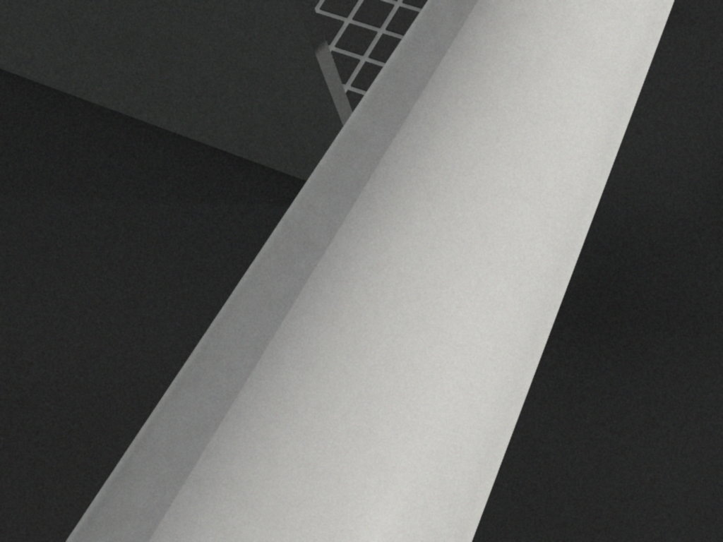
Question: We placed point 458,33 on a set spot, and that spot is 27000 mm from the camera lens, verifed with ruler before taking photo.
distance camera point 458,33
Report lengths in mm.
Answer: That 27000 mm doesn't fit this picture. I'd estimate 240 mm.

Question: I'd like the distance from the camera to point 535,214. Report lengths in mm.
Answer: Its depth is about 212 mm.

